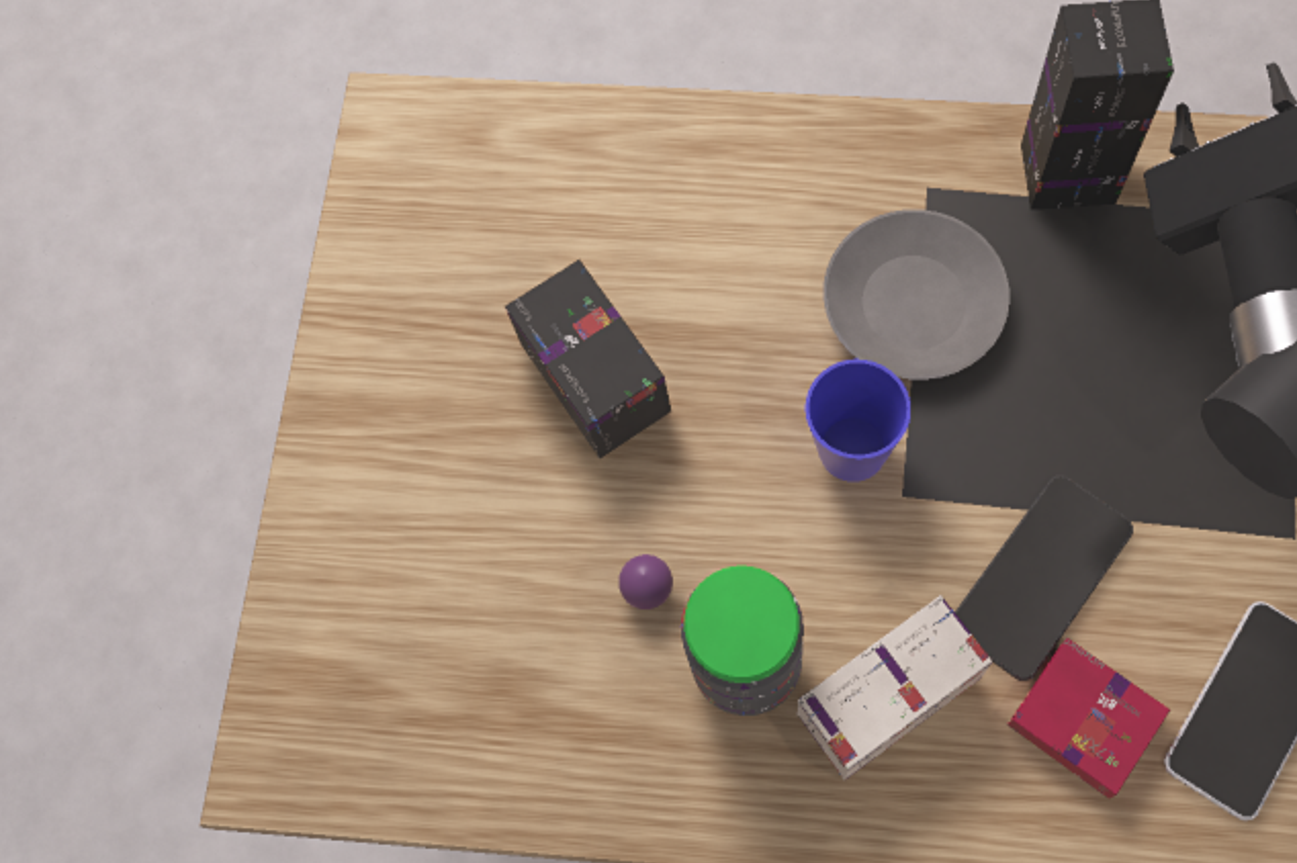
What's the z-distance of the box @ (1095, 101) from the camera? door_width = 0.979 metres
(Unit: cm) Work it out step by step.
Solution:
Physical span ~ 9.1 cm
Edges: (1039, 87), (1151, 120)
Span in pixels = sqrt((1151 - 1039)**2 + (120 - 87)**2) = 117 px
Focal length ~ 1540 px
Distance from the camera = focal length * physical span / span in pixels = 1540 * 9.1 / 117 = 119.8 cm
